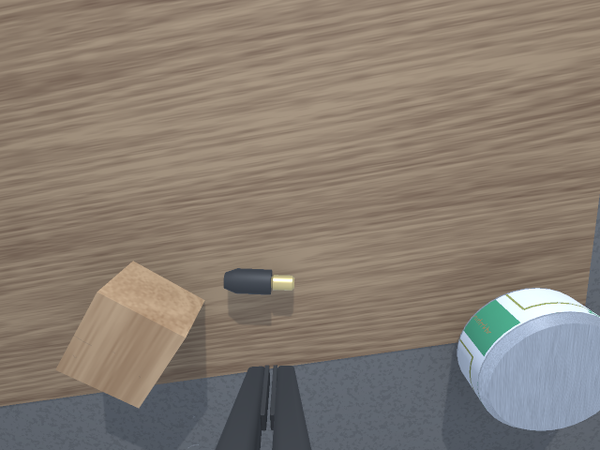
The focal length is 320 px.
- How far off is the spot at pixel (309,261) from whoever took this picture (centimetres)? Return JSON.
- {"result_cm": 19.8}
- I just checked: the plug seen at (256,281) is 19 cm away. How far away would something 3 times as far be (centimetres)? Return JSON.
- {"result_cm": 57}
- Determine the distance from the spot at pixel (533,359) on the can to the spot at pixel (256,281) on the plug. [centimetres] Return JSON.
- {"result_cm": 16.5}
